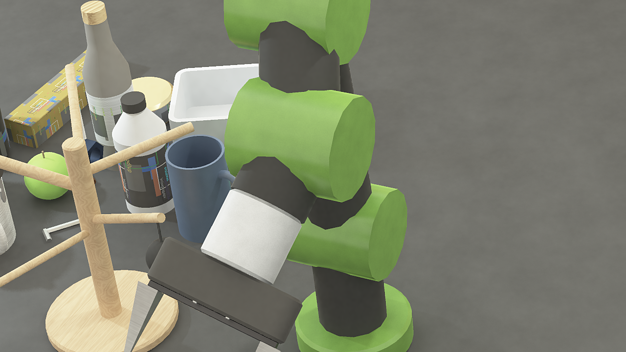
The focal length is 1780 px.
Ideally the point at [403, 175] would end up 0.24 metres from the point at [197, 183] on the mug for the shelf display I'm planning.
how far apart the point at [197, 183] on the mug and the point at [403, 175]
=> 0.28 metres
